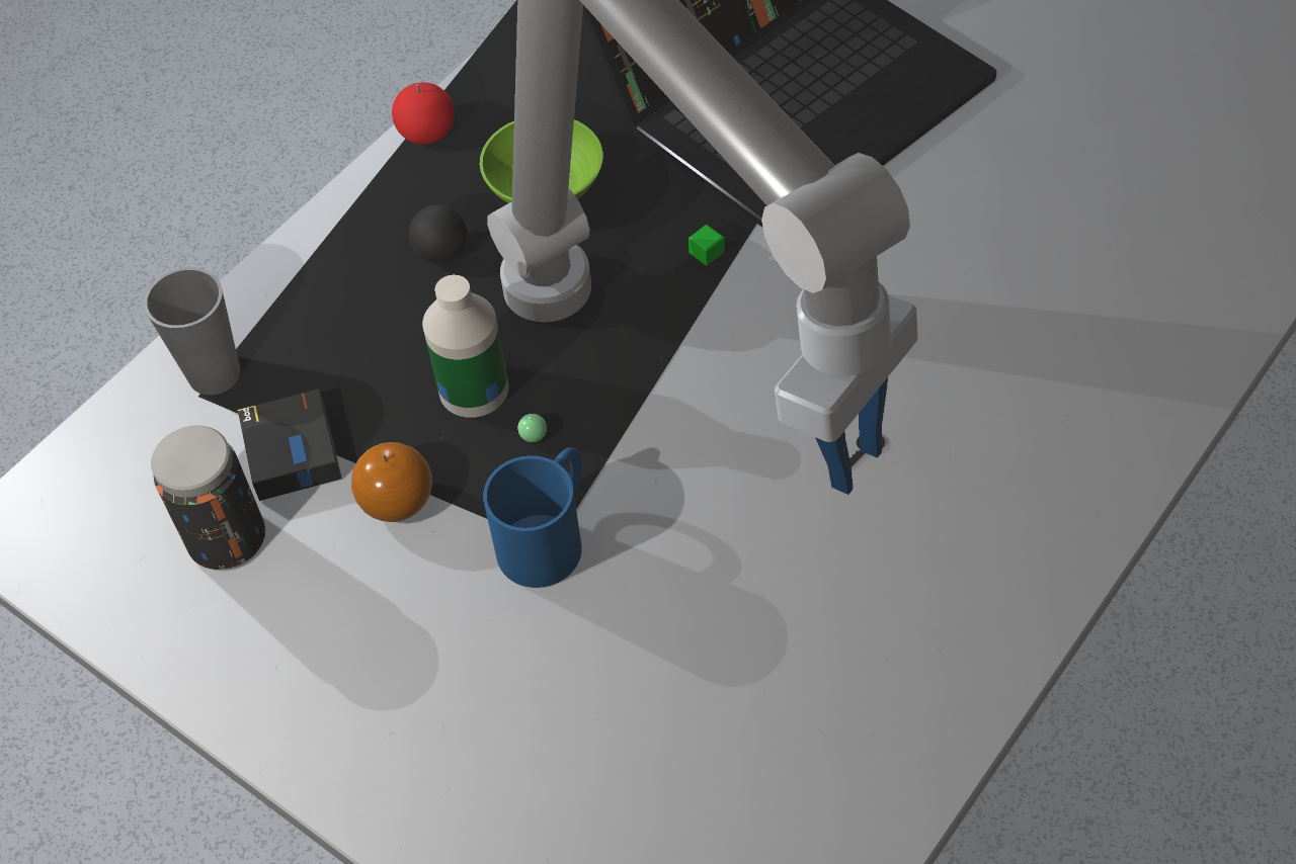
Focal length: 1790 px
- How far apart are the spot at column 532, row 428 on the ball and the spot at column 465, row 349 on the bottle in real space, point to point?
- 0.1m
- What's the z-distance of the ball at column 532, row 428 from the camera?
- 1.59m
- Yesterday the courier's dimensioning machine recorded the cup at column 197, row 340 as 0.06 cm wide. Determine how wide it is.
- 0.06 cm can't be right. It looks like about 0.06m.
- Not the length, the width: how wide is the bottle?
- 0.06m
